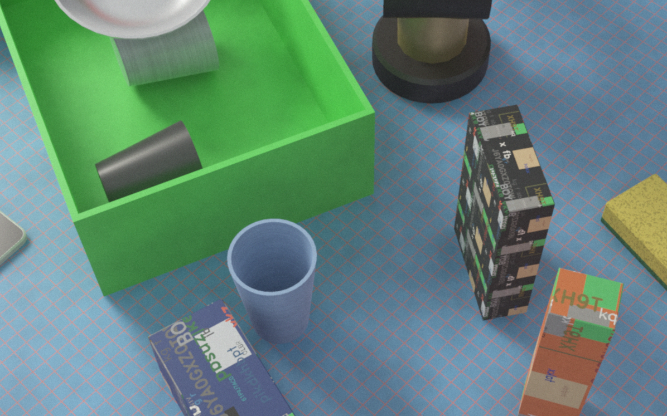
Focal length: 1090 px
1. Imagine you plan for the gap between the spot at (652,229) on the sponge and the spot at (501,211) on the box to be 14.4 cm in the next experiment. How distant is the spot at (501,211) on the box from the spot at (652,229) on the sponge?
21.2 cm
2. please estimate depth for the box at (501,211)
79.5 cm
